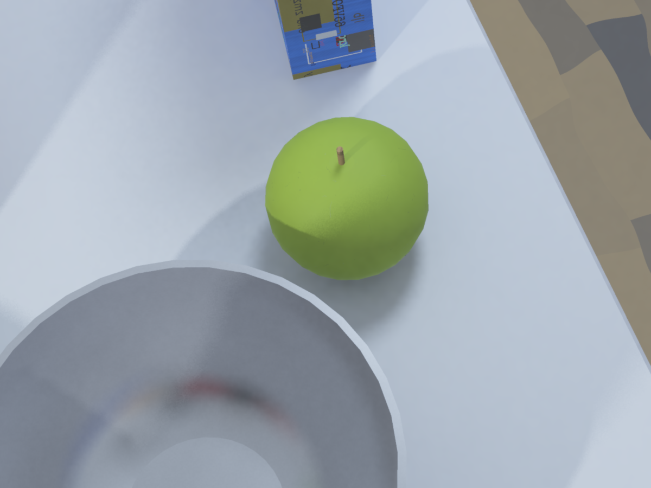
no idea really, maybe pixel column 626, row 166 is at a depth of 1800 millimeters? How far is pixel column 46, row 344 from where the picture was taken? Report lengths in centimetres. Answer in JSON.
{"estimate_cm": 51.5}
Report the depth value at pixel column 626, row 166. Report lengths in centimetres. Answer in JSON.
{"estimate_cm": 137.5}
